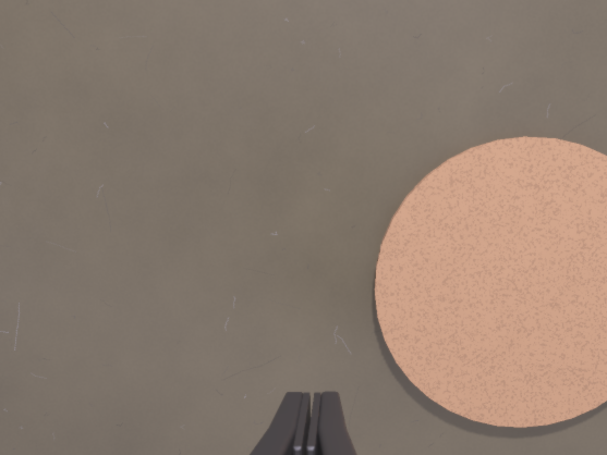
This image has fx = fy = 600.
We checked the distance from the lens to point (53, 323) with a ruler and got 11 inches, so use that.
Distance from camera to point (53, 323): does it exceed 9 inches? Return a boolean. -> true
